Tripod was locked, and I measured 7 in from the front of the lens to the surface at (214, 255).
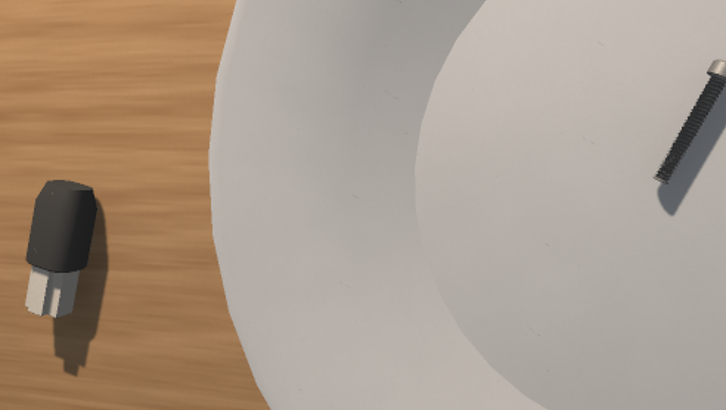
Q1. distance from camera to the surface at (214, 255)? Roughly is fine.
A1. 7 in

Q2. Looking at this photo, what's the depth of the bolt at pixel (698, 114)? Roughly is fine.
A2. 5 in

